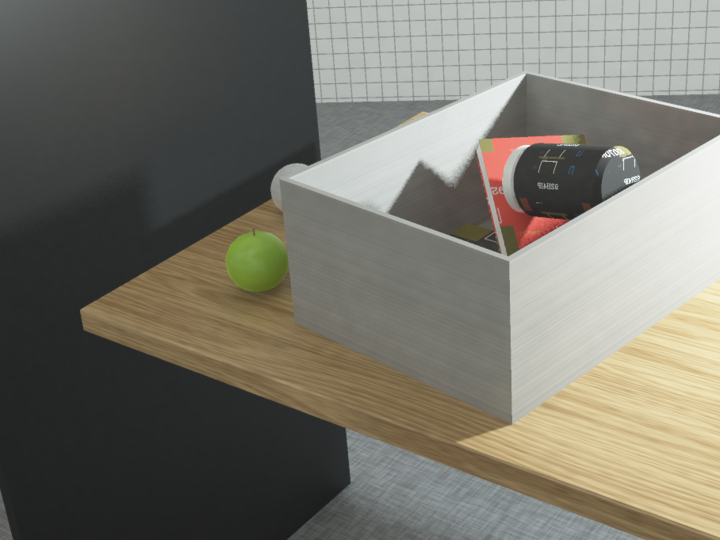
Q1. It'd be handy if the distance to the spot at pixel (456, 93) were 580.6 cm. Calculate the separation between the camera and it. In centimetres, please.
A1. About 420.8 cm from the camera.

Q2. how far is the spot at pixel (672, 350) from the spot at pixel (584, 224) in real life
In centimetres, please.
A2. About 19.2 cm apart.

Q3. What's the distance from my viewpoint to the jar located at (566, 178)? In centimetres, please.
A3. Roughly 124.2 cm from the viewpoint.

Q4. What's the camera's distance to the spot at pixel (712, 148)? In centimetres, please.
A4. 126.6 cm from the camera.

